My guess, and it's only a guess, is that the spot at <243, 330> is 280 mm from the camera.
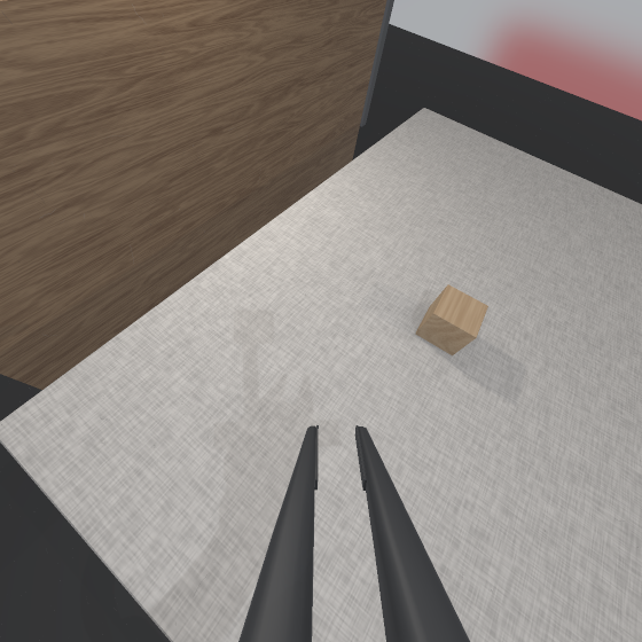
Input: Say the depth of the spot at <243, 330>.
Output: Approximately 362 mm
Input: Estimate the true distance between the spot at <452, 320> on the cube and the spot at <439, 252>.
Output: Approximately 189 mm
